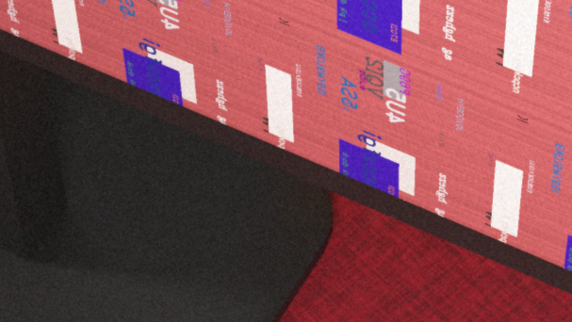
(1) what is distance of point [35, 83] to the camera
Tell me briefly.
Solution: Maybe 28.9 inches.
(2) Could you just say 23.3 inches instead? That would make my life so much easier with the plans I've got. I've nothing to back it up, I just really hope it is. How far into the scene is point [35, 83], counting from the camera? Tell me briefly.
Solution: 28.9 inches.
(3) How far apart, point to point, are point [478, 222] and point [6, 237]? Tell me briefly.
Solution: About 8.6 inches.
